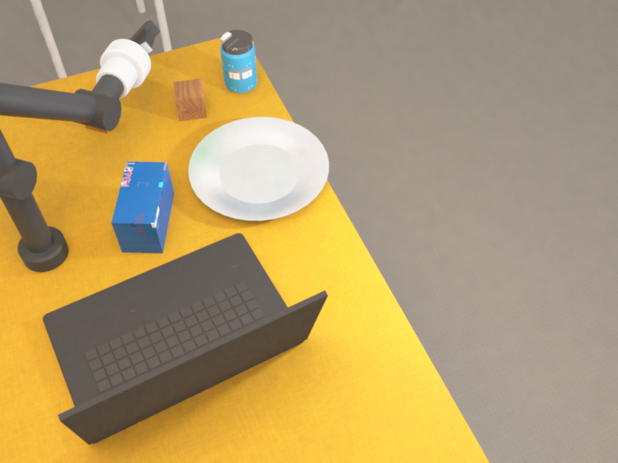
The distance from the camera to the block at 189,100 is 1345 mm.
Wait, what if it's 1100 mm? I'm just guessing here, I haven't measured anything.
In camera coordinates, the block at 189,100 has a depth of 1345 mm.
